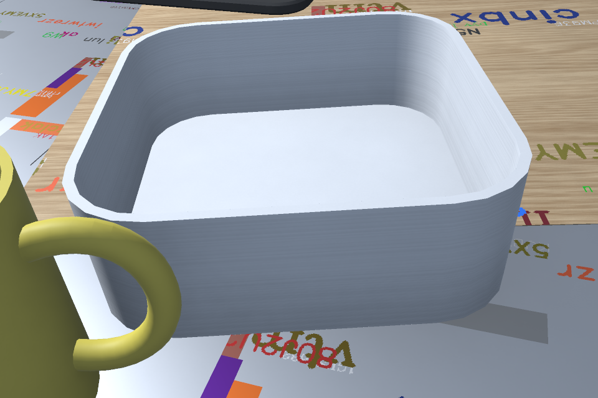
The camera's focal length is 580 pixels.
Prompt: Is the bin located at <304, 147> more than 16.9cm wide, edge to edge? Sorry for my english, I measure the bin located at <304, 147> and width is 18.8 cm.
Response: Yes.

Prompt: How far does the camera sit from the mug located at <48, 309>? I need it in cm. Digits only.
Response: 19.6

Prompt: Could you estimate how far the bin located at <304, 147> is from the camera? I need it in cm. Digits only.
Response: 36.3

